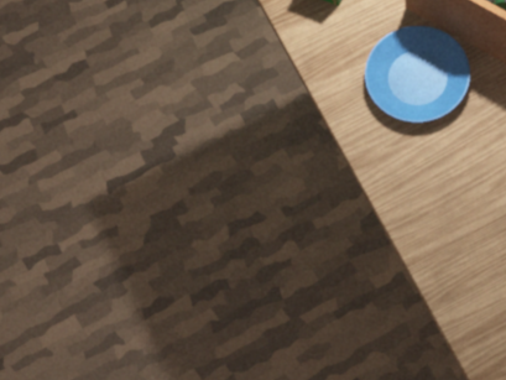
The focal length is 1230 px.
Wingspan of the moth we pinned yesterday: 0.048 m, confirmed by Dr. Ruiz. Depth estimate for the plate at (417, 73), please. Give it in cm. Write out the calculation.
True span ≈ 18.4 cm
Endpoints: (365, 73), (469, 73)
Span in the image = 469 - 365 = 104 px
Depth = focal length · true span / span in the image = 1230 · 18.4 / 104 = 217.6 cm
